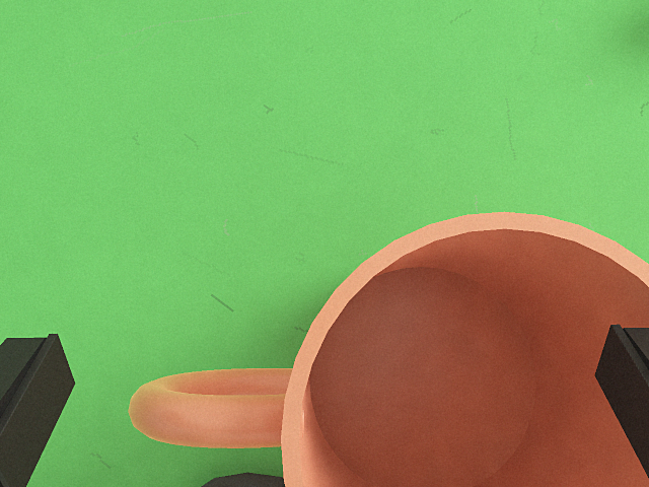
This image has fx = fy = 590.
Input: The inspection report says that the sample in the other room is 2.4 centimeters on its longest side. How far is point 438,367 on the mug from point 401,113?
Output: Approximately 8.5 centimeters.
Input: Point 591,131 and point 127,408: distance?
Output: Approximately 17.7 centimeters.
